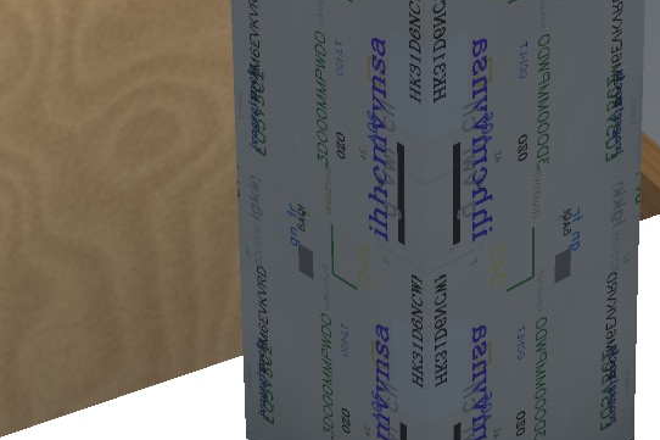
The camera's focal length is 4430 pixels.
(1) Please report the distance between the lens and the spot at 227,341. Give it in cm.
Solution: About 154.2 cm
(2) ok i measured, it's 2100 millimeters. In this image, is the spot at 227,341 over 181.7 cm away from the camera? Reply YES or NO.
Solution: YES
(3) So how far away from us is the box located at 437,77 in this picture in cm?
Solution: About 138 cm
